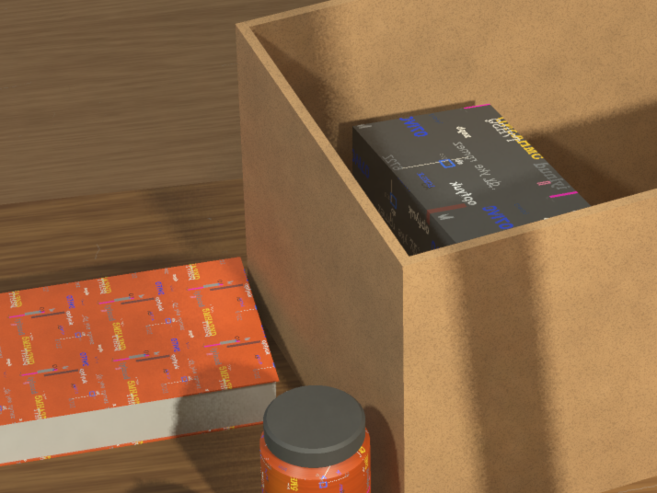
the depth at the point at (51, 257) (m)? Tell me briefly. Approximately 2.03 metres.
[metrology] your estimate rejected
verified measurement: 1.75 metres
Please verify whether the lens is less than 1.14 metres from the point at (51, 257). Nope.
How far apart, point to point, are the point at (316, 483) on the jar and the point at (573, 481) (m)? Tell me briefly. It comes to 0.16 metres.
